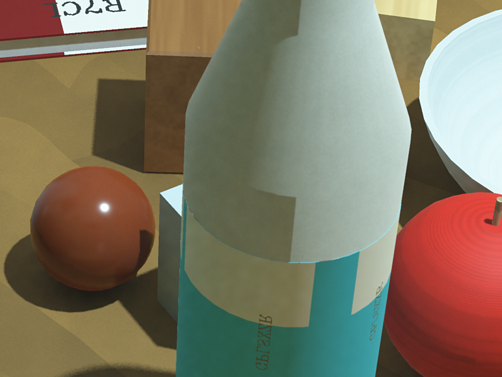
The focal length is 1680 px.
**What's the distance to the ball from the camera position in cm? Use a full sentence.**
The depth at the ball is 55.8 centimeters.

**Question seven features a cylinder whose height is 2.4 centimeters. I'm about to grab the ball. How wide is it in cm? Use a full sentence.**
The width of the ball is 4.2 centimeters.

